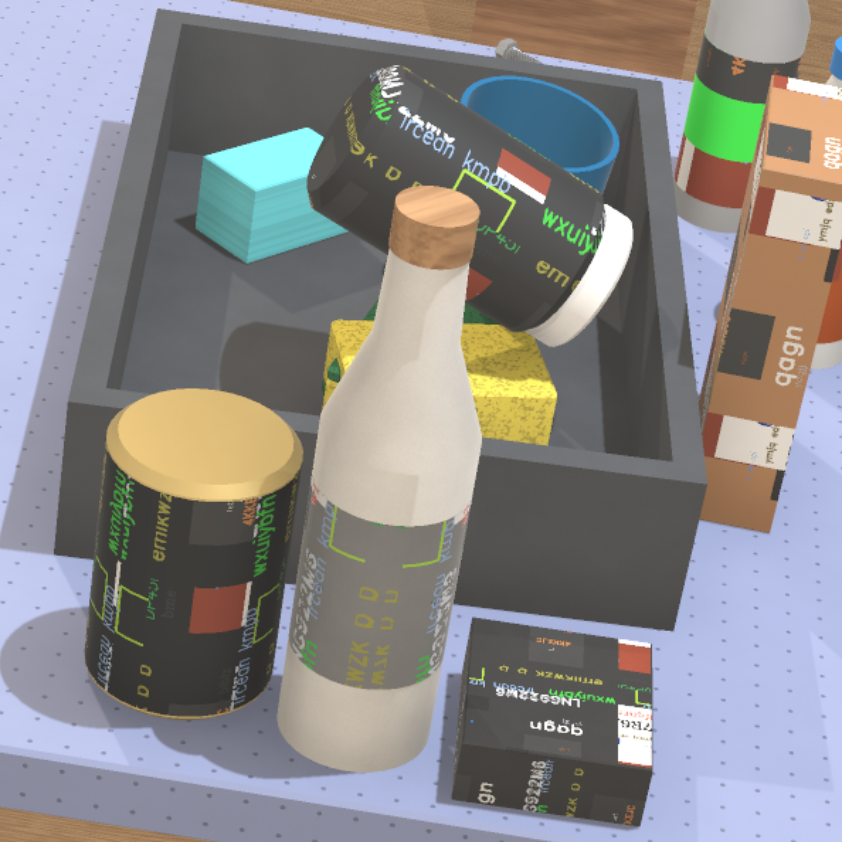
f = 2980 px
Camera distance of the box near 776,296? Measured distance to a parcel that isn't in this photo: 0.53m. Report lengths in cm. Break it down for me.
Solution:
Actual size ≈ 19.9 cm
Edges: (725, 523), (823, 85)
Size in the image = √((823 − 725)² + (523 − 85)²) = 449 px
Distance from the camera = focal length × actual size ÷ size in the image = 2980 × 19.9 ÷ 449 = 132.1 cm
